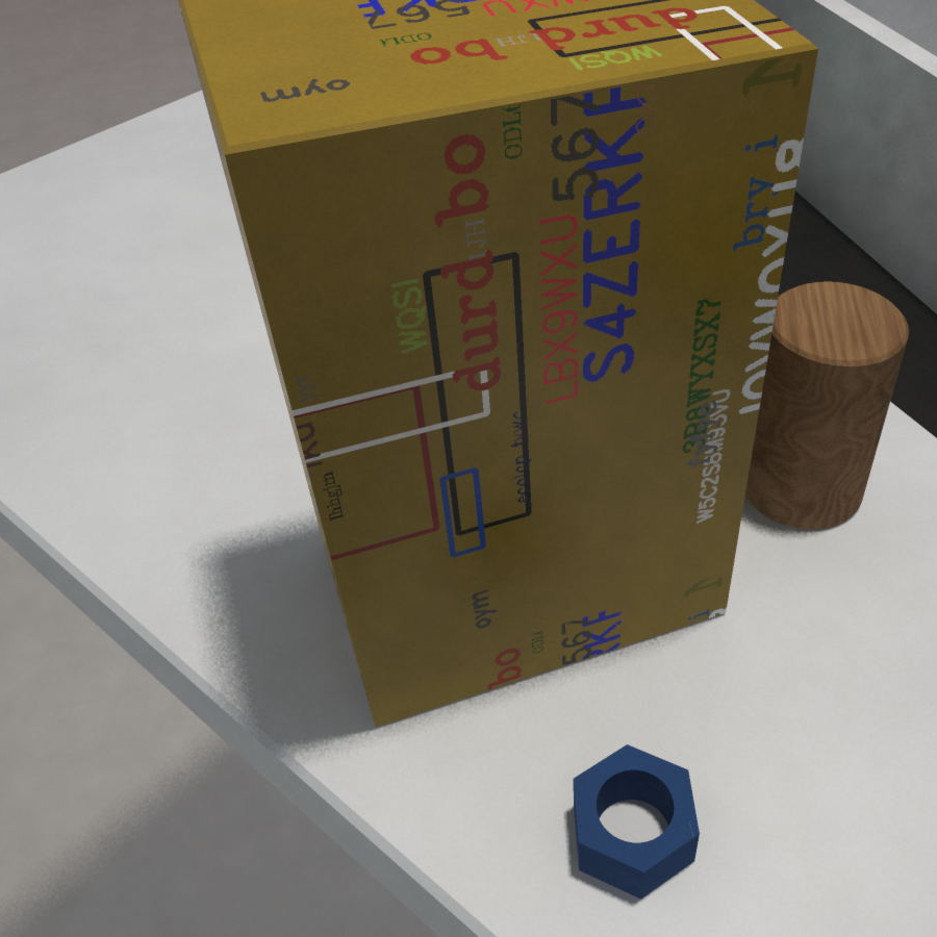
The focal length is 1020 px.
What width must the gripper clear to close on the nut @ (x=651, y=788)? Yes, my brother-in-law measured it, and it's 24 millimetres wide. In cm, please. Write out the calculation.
Real size = 2.4 cm (your figure)
Answer: 2.4 cm
